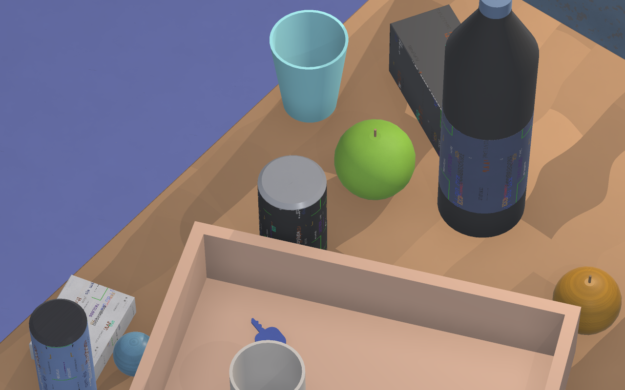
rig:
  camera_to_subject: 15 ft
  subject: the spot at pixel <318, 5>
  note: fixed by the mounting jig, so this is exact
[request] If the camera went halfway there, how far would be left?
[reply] It works out to 7.5 ft.
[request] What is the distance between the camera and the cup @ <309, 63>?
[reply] That's 9.9 ft.
